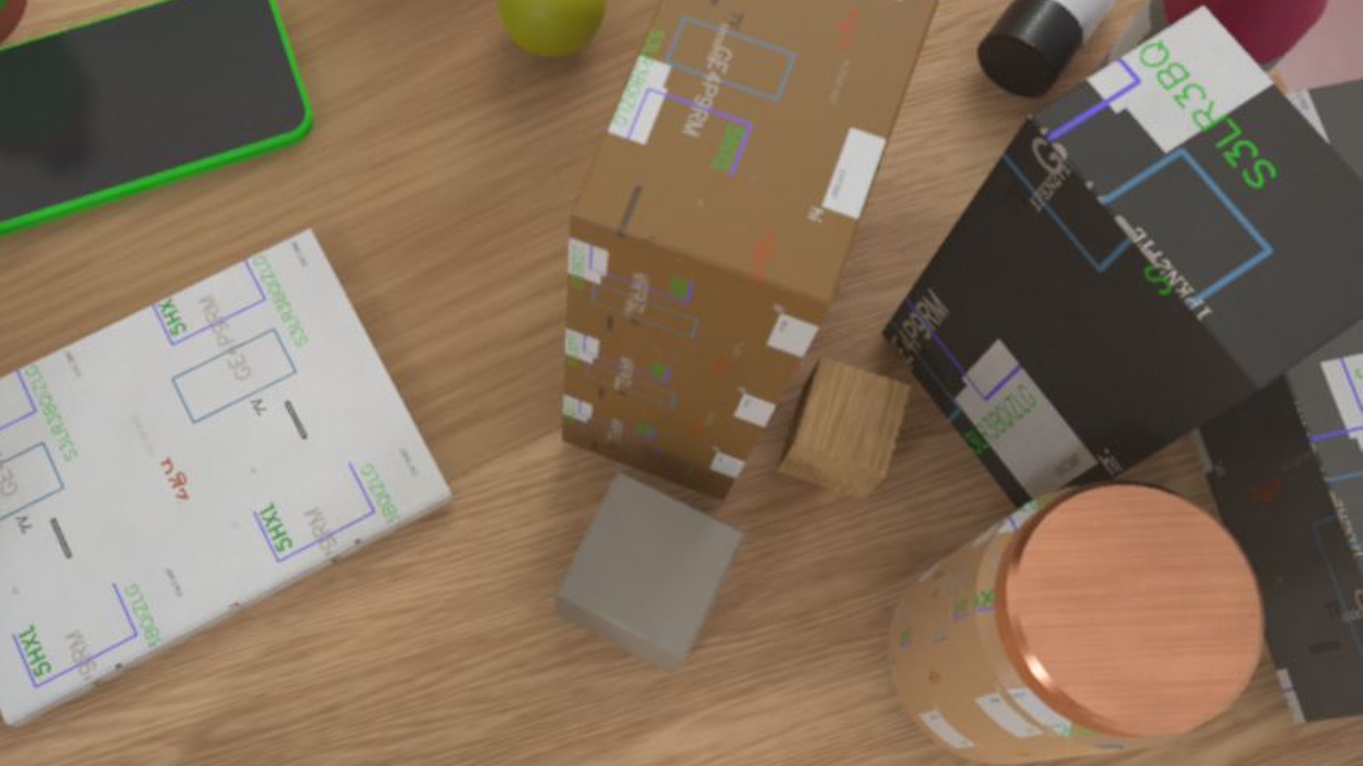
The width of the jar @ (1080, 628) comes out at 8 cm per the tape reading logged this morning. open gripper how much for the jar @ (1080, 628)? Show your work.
Real size = 8.0 cm (given)
Answer: 8.0 cm
